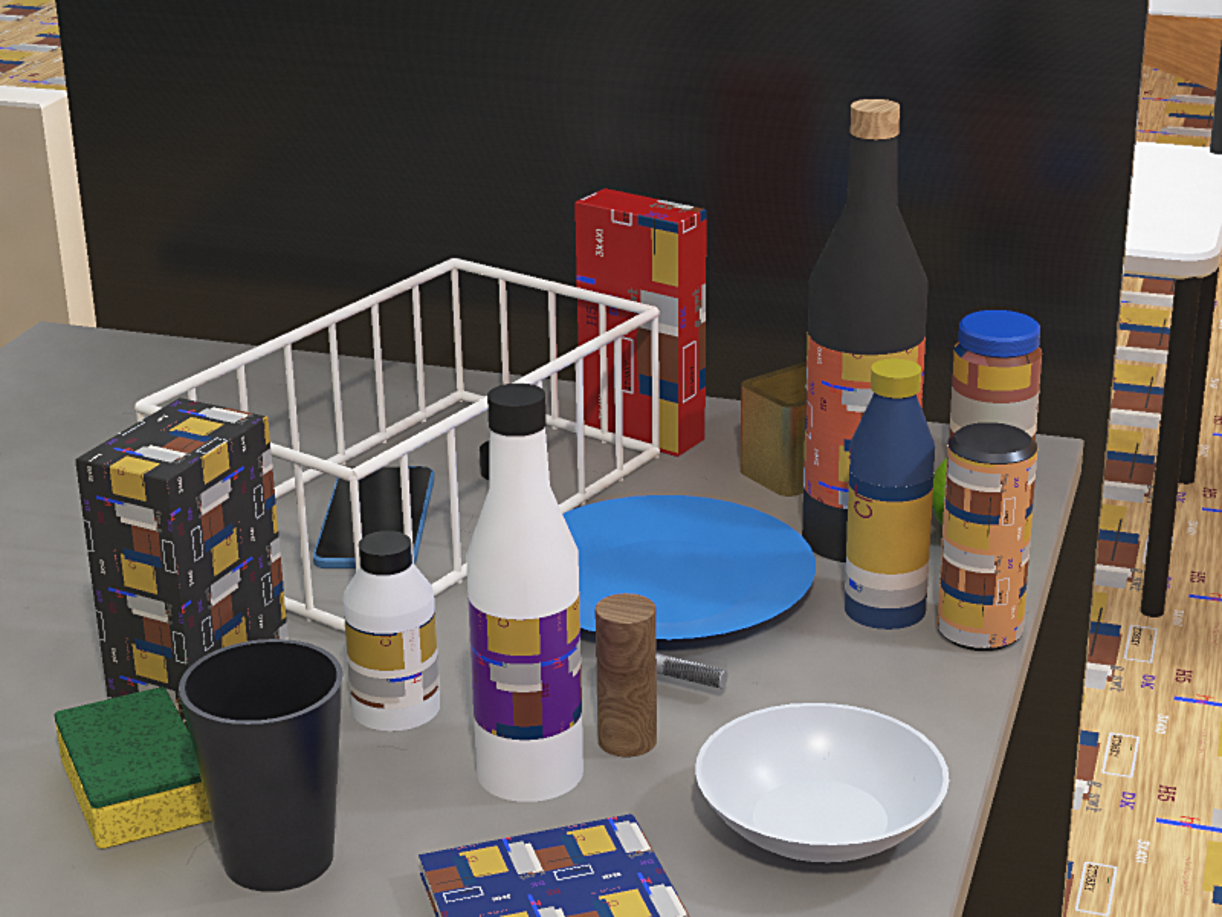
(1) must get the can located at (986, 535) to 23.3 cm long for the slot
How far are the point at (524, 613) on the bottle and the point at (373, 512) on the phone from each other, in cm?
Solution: about 37.6 cm
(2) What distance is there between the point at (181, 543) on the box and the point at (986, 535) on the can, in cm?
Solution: about 47.1 cm
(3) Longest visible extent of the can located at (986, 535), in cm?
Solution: about 14.1 cm
